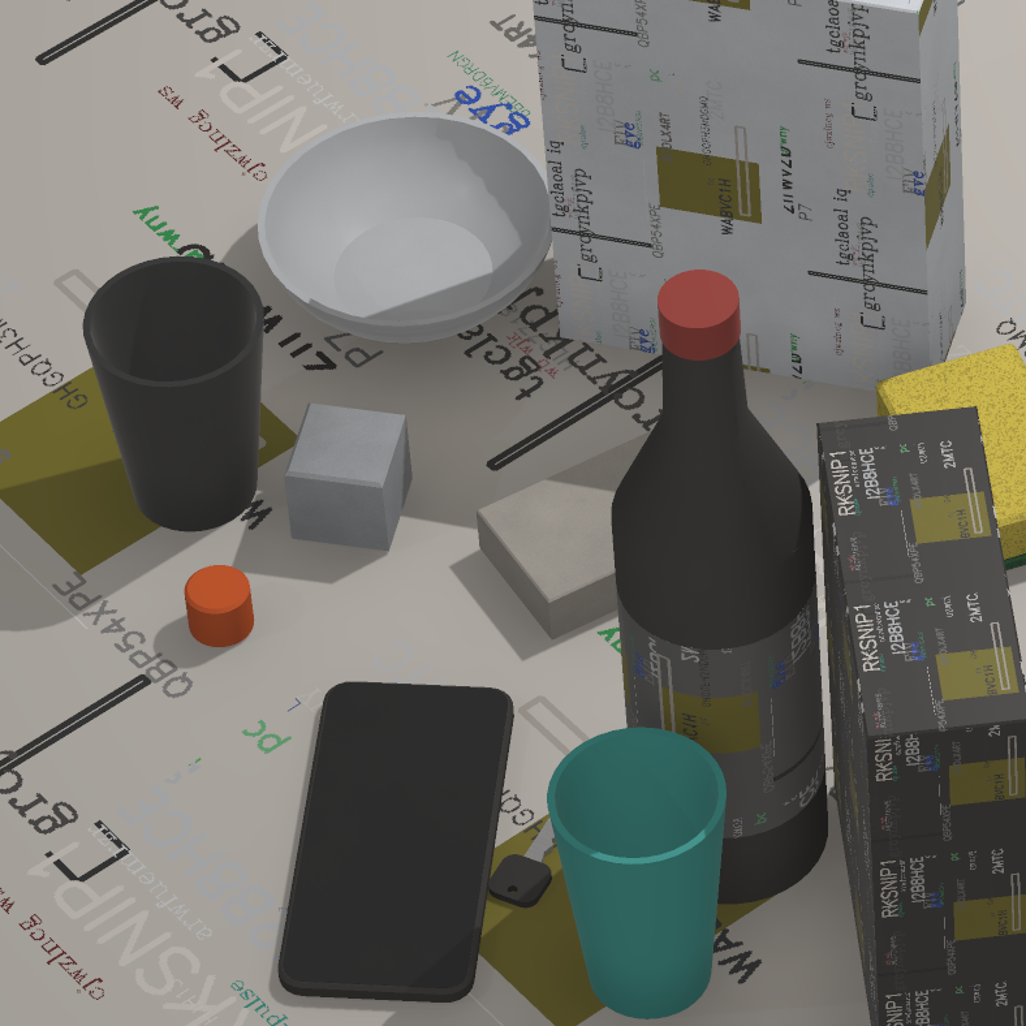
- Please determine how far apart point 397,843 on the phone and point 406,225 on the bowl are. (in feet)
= 1.1
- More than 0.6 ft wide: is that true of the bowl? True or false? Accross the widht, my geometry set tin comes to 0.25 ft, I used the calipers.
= false
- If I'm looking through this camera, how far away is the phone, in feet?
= 10.5
